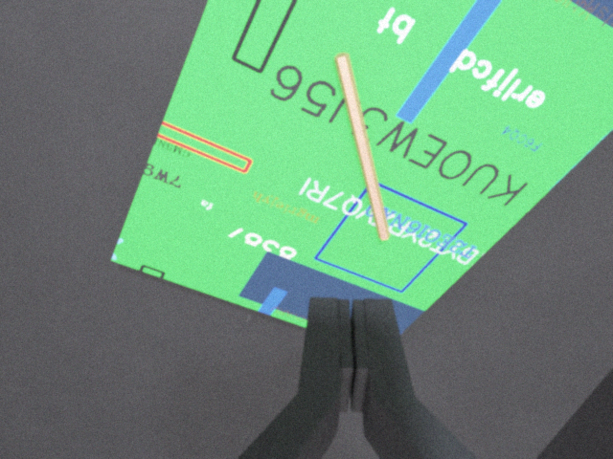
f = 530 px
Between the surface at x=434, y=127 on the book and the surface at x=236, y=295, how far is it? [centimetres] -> ~11.4 centimeters
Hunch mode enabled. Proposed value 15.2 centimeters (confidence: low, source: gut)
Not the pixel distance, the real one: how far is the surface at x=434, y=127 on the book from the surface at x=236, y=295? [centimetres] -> About 11.4 centimeters apart.
